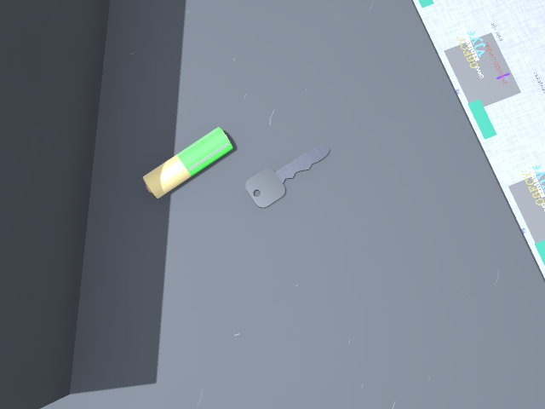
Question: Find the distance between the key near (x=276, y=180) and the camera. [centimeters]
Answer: 30.1 cm

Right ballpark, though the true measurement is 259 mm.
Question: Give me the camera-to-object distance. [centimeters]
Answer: 25.9 cm

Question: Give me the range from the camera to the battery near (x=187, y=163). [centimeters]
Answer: 25.1 cm

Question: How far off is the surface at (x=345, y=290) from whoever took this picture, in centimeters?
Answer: 25.3 cm

